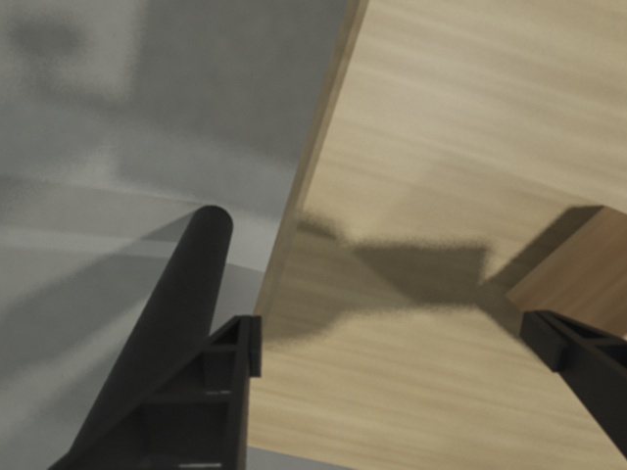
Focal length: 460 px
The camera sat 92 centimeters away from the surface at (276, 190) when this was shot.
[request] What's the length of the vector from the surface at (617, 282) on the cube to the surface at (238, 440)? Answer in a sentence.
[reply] I get 10.5 centimeters.
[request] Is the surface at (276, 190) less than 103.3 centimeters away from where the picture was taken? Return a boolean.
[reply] True
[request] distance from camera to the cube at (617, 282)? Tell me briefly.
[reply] 12.1 centimeters from the camera.
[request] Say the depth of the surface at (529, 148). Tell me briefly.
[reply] Depth: 13.3 centimeters.
